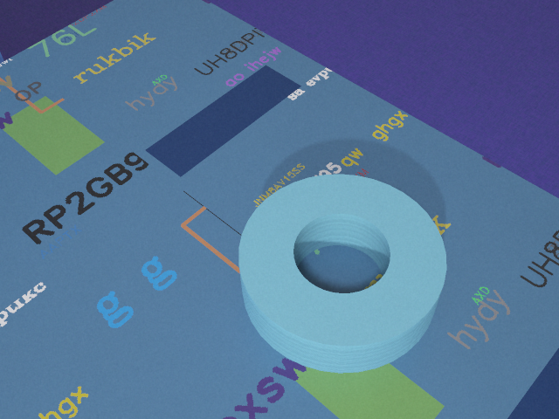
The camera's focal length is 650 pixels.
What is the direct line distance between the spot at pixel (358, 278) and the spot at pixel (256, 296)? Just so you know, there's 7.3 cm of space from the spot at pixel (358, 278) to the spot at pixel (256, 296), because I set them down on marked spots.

7.3 cm

